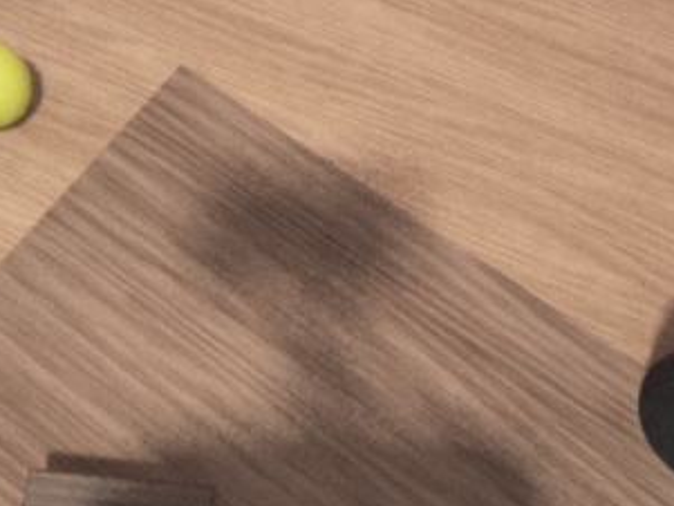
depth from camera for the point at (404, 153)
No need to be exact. 29 centimetres
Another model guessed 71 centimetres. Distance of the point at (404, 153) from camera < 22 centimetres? no
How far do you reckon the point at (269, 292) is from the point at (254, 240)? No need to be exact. 2 centimetres
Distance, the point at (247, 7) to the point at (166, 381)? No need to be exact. 16 centimetres
